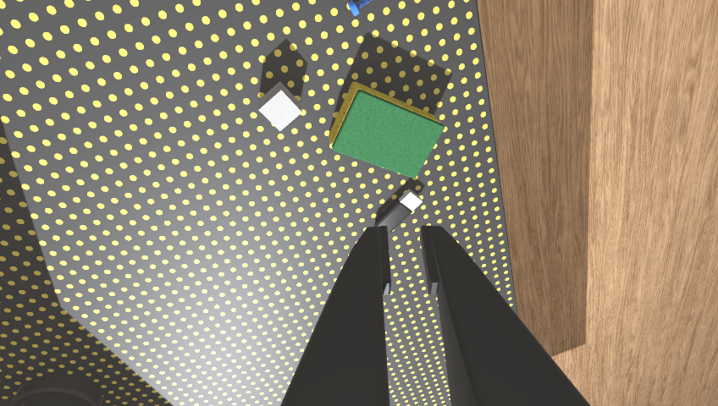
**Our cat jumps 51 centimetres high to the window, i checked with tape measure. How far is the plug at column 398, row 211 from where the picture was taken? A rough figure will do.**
43 centimetres

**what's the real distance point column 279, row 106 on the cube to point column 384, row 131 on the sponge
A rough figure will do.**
9 centimetres

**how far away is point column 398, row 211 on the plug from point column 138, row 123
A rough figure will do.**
26 centimetres

